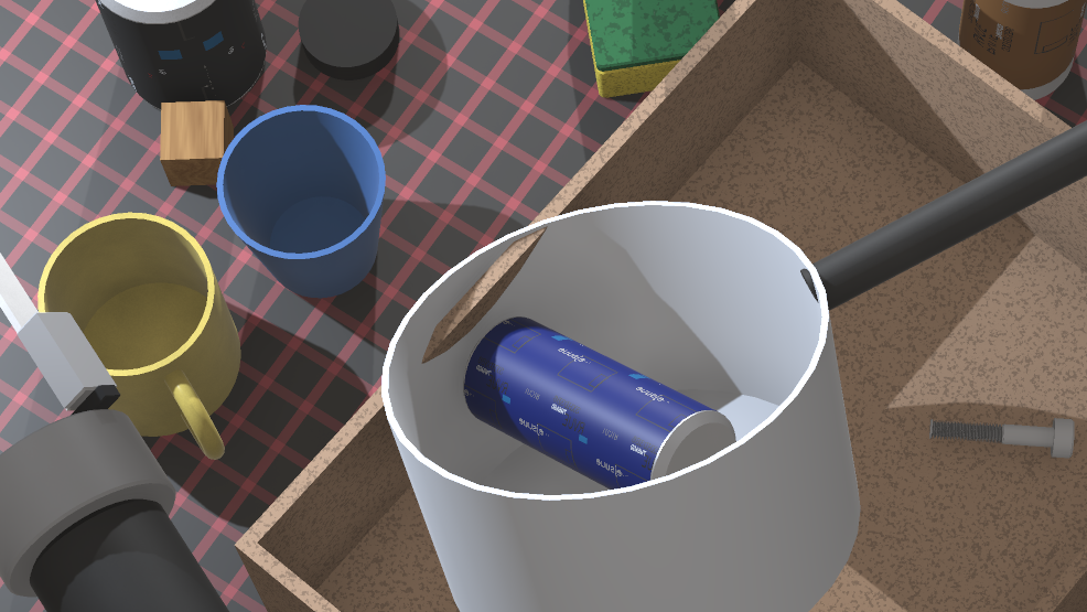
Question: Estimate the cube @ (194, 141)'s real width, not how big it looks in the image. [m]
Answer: 0.03 metres

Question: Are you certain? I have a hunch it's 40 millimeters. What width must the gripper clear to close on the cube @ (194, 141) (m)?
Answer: 0.03 metres

